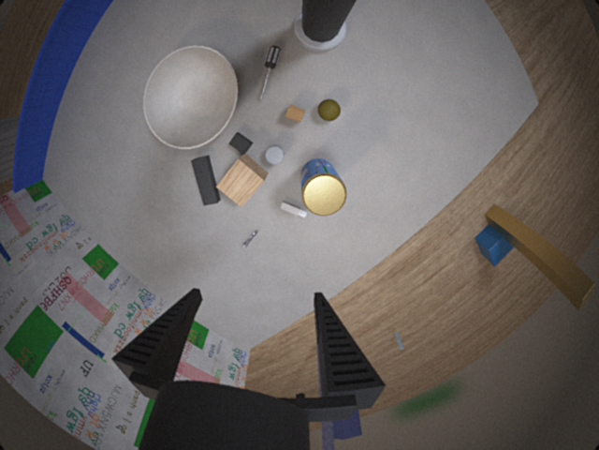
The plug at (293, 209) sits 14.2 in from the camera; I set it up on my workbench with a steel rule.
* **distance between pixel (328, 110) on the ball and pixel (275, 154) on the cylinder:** 3.7 in
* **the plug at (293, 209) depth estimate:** 14.2 in
